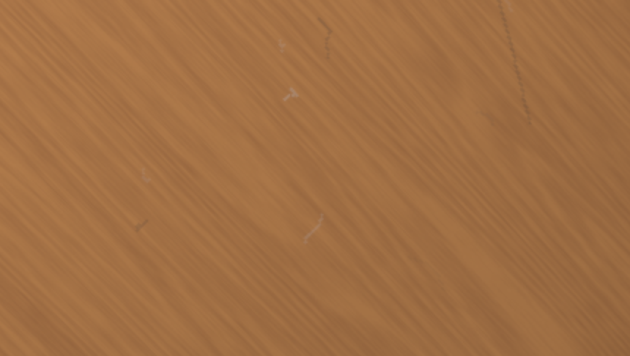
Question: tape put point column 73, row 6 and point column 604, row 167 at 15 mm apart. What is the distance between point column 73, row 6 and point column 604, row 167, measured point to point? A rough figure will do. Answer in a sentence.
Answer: It looks closer to 15 cm, so I'd double-check that 15 mm.

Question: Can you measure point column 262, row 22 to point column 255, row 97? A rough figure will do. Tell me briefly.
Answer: Close to 2 cm.

